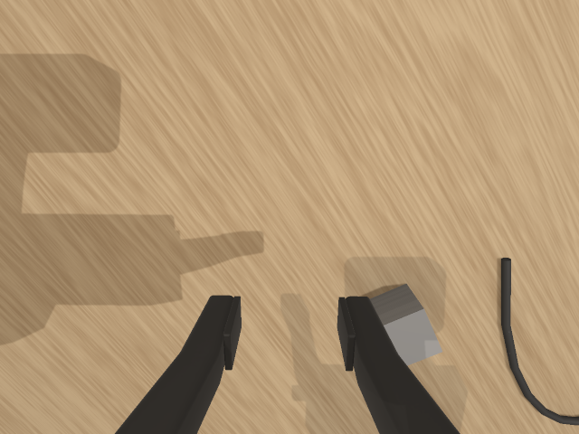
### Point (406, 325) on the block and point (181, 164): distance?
15.6 centimeters.

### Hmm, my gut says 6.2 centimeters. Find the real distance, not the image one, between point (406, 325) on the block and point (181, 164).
15.6 centimeters.

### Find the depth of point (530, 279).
22 centimeters.

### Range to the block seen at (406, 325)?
19.4 centimeters.

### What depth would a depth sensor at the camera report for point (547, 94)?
19 centimeters.

